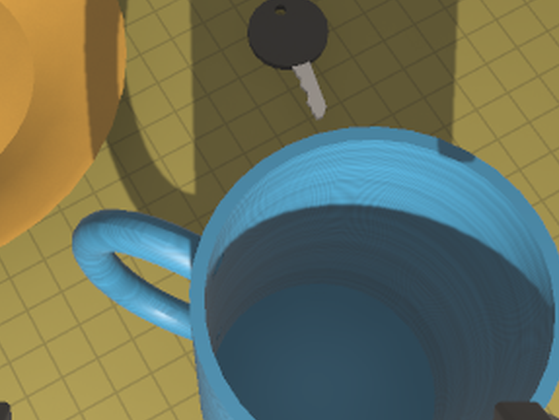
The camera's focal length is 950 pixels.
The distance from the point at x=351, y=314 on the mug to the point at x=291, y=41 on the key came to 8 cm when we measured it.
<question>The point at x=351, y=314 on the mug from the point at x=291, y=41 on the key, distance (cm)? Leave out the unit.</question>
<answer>8</answer>
